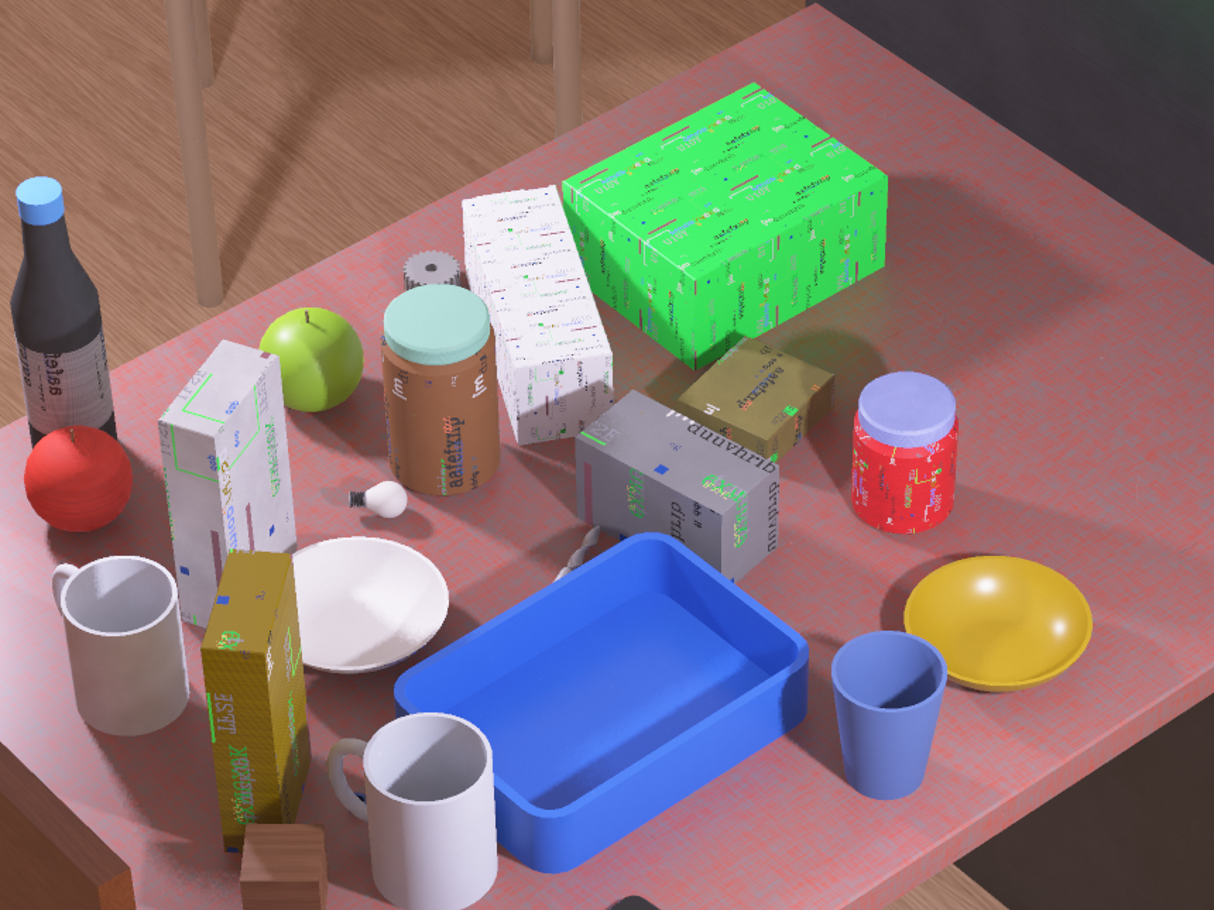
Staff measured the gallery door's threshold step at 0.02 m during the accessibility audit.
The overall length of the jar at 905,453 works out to 0.11 m.
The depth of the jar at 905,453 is 2.74 m.
